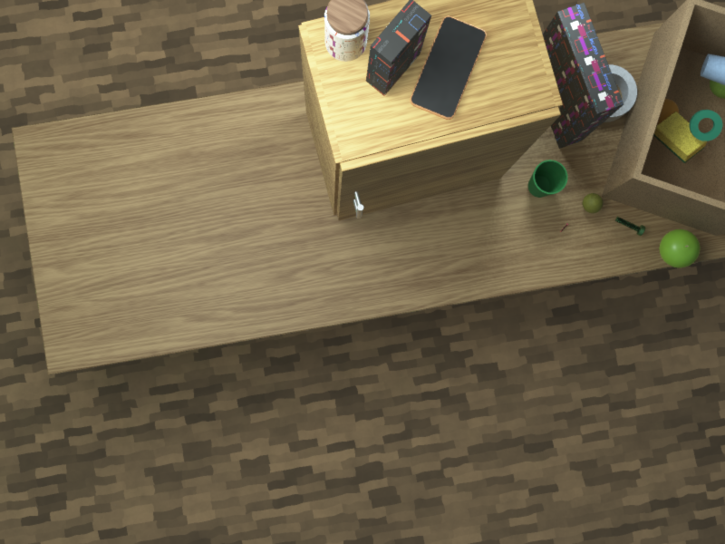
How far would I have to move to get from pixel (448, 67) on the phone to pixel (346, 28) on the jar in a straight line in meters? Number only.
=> 0.21
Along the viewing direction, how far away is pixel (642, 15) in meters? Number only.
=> 2.84
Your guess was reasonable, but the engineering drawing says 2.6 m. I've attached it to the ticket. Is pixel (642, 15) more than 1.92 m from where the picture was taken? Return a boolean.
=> True
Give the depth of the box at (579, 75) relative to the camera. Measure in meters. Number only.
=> 1.71
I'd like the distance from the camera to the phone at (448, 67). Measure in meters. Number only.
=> 1.44
